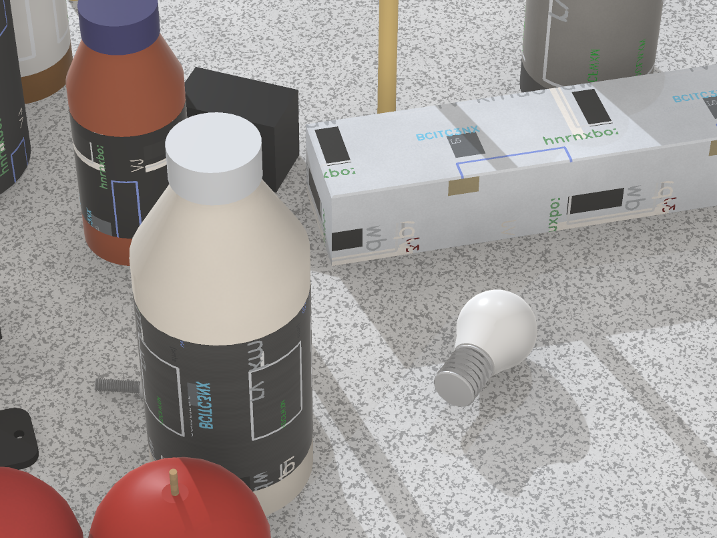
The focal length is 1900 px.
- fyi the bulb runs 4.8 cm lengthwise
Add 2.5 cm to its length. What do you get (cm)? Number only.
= 7.3
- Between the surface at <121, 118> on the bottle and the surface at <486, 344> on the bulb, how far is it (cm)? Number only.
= 16.1
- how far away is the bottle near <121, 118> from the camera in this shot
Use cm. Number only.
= 71.5
